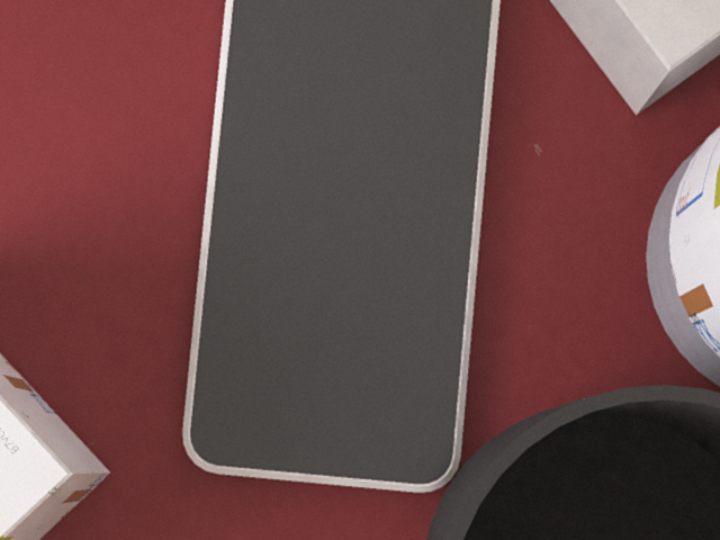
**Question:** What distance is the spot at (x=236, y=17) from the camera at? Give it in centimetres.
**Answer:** 51 cm

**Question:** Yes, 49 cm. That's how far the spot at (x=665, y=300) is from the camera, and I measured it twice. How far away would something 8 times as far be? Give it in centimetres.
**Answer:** 392 cm

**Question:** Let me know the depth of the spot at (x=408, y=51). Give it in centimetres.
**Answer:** 50.7 cm

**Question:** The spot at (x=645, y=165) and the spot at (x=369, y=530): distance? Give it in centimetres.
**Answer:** 11.8 cm

